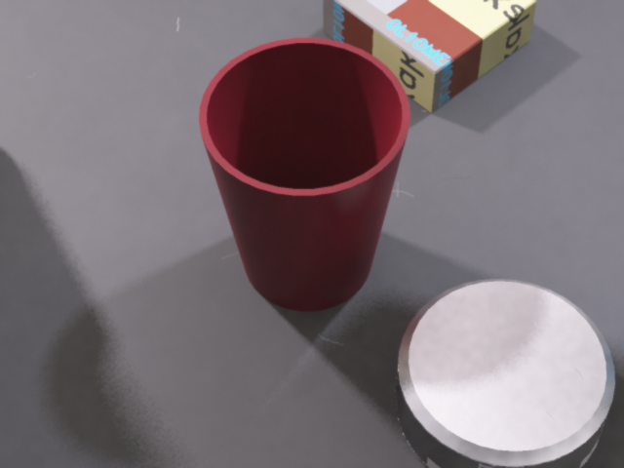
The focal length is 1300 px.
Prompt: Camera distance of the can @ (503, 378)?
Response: 0.503m.

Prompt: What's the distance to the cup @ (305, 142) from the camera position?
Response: 0.565m.

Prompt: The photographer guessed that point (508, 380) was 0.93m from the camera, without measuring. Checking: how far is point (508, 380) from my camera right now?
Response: I'd estimate 0.502m.

